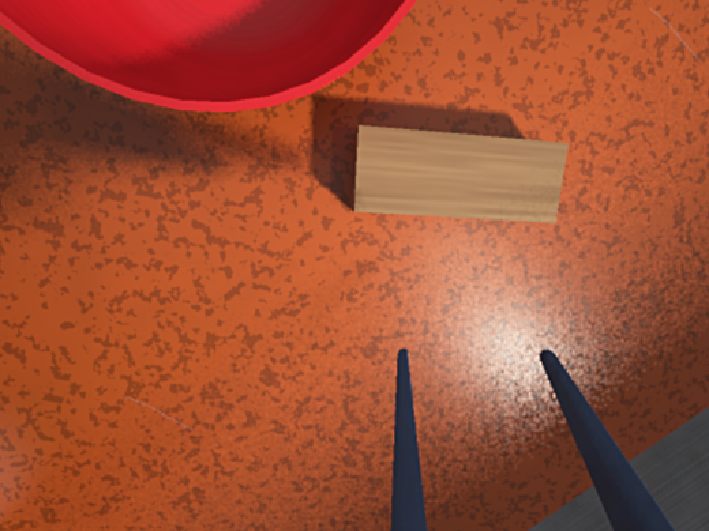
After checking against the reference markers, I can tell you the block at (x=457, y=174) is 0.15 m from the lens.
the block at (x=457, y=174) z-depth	0.15 m
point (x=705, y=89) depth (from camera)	0.174 m
